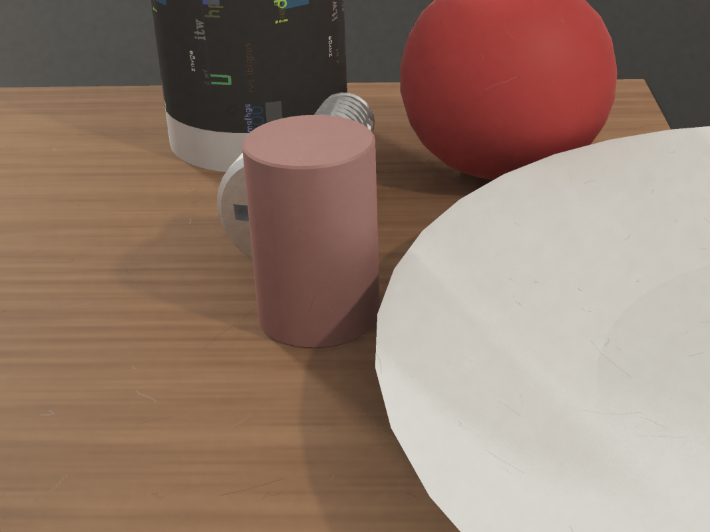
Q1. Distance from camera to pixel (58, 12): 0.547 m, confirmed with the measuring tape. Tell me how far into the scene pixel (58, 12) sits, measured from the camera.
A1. That's 0.547 m.

